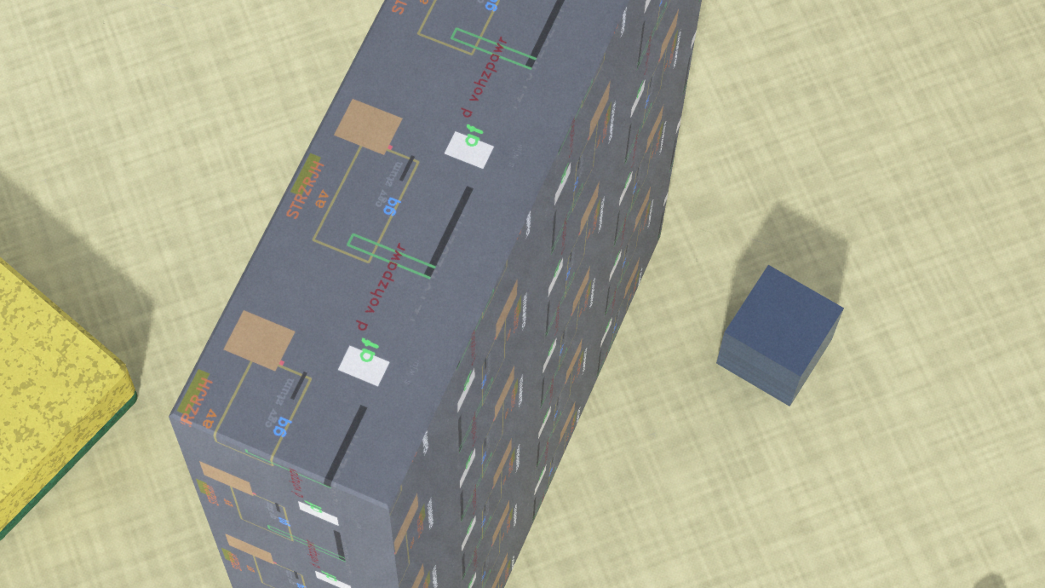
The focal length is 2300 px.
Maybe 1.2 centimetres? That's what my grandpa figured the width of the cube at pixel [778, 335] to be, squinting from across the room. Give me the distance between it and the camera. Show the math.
Physical size ≈ 3.2 cm
Edge pixels: (738, 311), (819, 358)
Size in pixels = √((819 - 738)² + (358 - 311)²) = 94 px
Depth = focal length · physical size / size in pixels = 2300 · 3.2 / 94 = 78.3 cm
